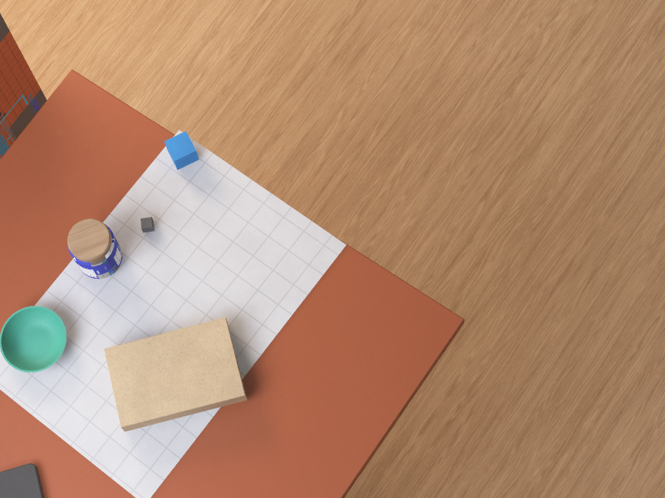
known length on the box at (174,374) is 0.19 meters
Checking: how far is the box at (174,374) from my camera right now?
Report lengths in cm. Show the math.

True span = 19.0 cm (as stated)
Edges: (113, 390), (236, 358)
Apparent span = √((236 − 113)² + (390 − 358)²) = 127 px
Focal length ≈ 1330 px
Distance from the camera = focal length × true span ÷ apparent span = 1330 × 19.0 ÷ 127 = 199.0 cm
